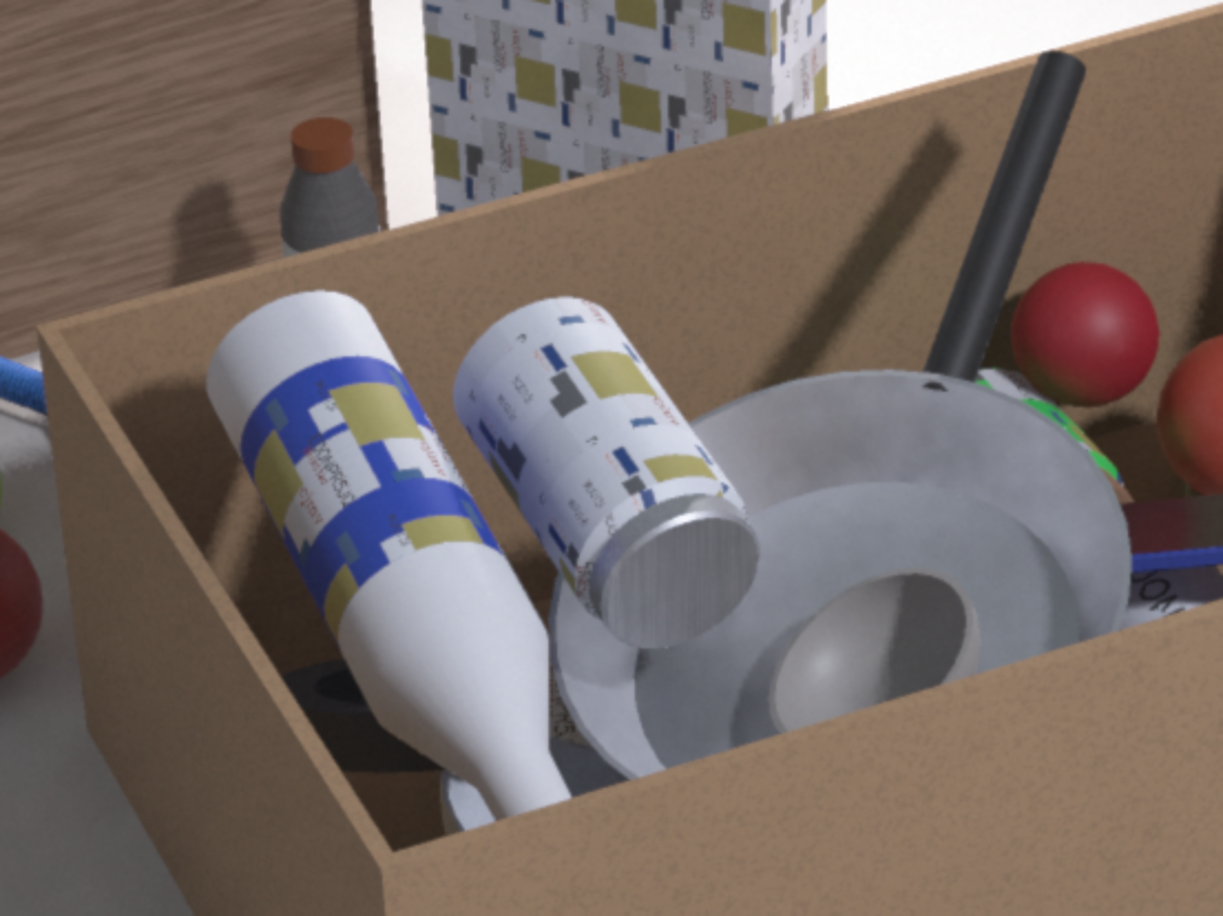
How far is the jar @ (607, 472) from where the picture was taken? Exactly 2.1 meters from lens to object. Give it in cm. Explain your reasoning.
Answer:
Depth = 210.0 cm, as given
So the depth is 210.0 cm.
